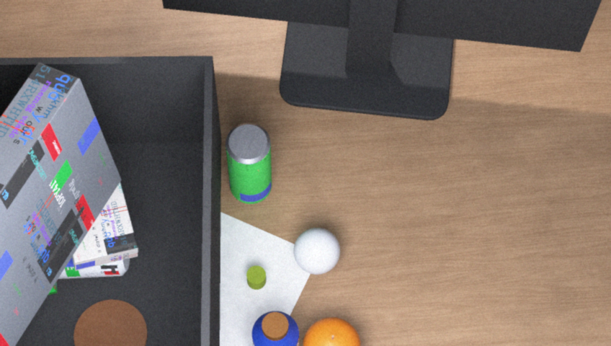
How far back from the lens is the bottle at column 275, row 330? About 1.53 m.
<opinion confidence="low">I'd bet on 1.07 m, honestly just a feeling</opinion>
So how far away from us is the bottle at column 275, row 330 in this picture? About 1.53 m.
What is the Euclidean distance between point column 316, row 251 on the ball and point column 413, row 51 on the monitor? About 0.32 m.
